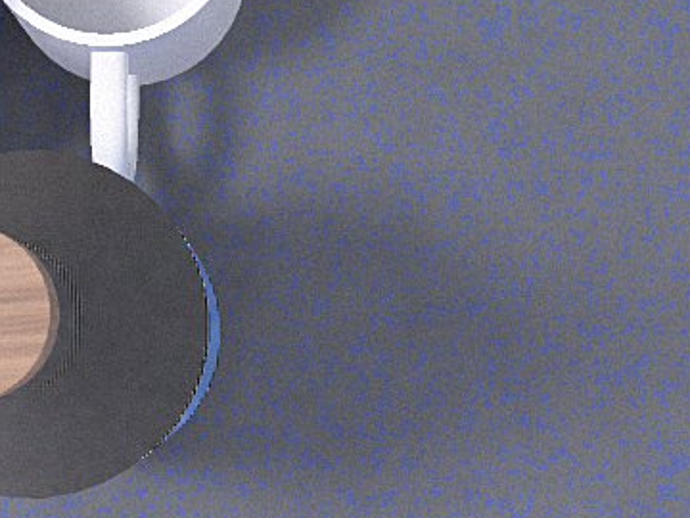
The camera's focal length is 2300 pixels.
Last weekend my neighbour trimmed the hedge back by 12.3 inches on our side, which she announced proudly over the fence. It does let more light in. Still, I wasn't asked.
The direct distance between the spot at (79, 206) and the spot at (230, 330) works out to 8.4 inches.
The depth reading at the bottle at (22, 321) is 15.2 inches.
